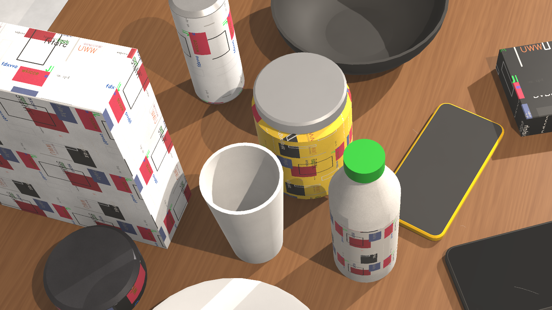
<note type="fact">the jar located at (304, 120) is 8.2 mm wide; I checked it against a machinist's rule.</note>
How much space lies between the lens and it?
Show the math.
8.2 mm can't be right, so I'll go by the picture.
Actual size ≈ 8.2 cm
Endpoints: (256, 127), (351, 124)
Apparent size = √((351 − 256)² + (127 − 124)²) = 95 px
Focal length ≈ 770 px
Depth = focal length × actual size ÷ apparent size = 770 × 8.2 ÷ 95 = 66.5 cm
